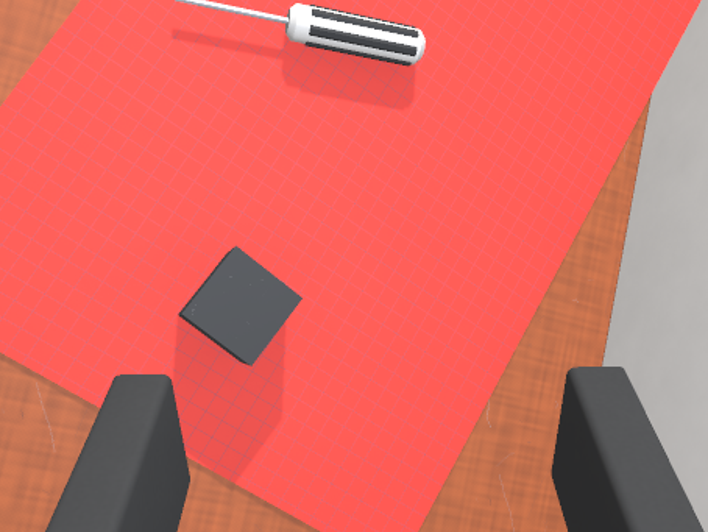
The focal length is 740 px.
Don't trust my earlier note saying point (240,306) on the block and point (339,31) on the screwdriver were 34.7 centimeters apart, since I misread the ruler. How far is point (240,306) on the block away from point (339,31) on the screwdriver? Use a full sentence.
The vector from point (240,306) on the block to point (339,31) on the screwdriver has a length of 14.5 centimeters.

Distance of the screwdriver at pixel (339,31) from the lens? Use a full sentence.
The camera sees the screwdriver at pixel (339,31) at a depth of 36.7 centimeters.

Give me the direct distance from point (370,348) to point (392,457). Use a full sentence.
Taking depth into account, point (370,348) and point (392,457) are 5.7 centimeters apart.

